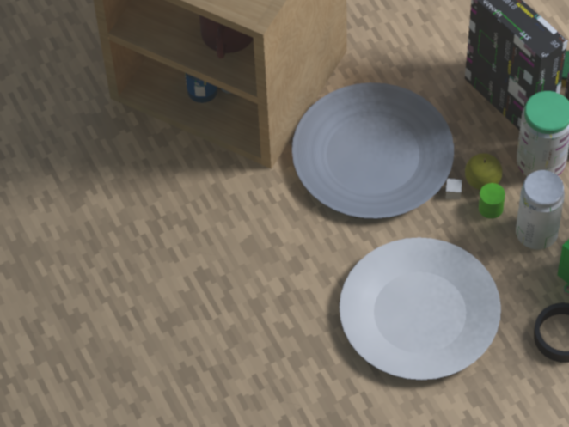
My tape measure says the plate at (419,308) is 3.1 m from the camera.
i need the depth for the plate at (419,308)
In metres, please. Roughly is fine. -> According to the information above, 3.1 m.
